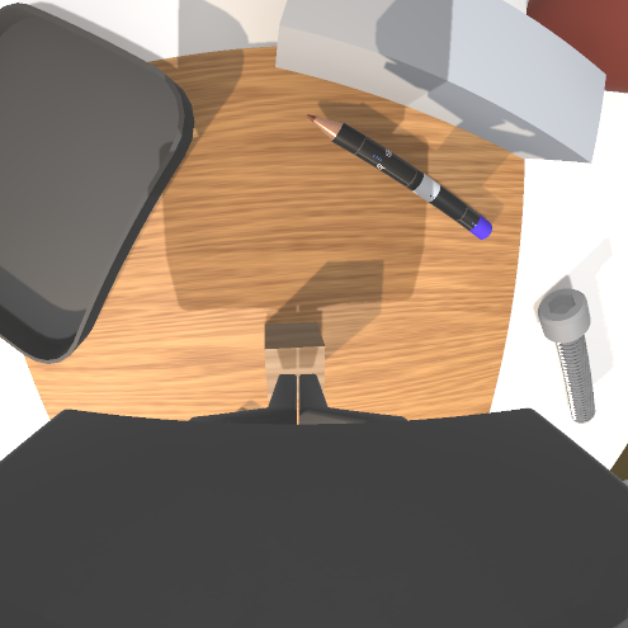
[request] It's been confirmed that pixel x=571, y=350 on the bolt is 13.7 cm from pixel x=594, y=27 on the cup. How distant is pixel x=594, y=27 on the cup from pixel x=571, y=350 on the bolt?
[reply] 13.7 cm
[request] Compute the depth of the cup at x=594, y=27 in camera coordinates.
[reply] 6.9 cm
